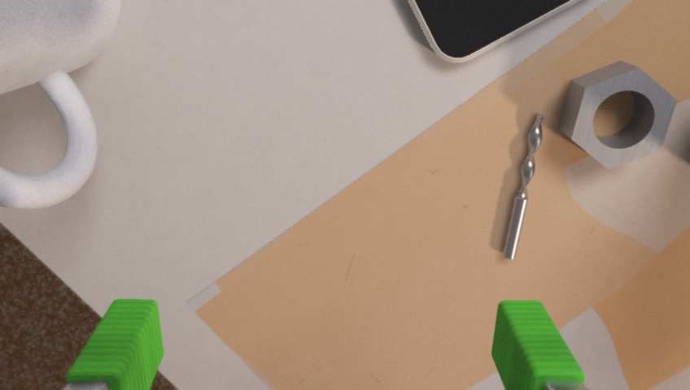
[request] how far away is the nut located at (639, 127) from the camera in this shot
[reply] 213 mm.
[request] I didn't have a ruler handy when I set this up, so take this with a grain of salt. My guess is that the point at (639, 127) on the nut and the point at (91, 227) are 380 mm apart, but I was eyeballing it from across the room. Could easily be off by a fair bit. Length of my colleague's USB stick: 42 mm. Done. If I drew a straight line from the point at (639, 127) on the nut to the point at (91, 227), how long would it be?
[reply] 223 mm.
